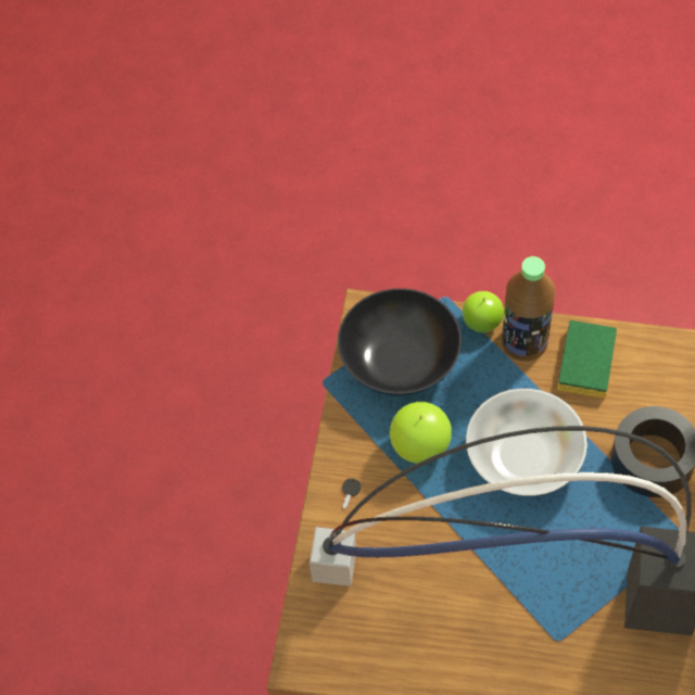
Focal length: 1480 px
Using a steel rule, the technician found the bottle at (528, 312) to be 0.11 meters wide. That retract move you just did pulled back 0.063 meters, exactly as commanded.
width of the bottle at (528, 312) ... 0.11 meters
